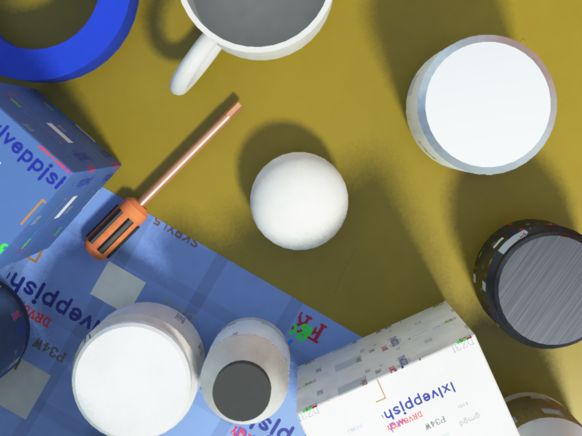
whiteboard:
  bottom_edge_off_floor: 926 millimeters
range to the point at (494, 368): 1019 millimeters
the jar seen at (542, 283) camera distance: 921 millimeters
